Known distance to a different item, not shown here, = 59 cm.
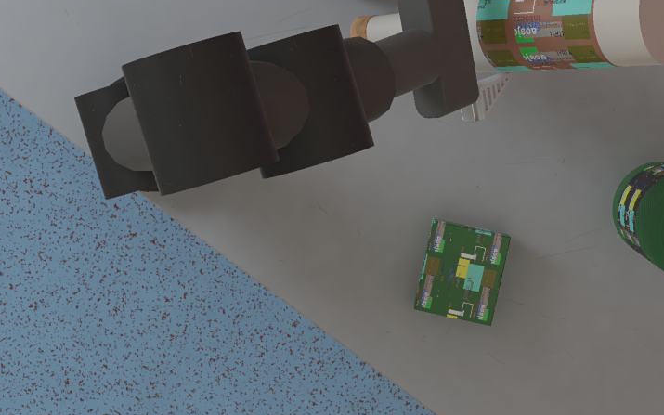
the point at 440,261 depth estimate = 166 cm
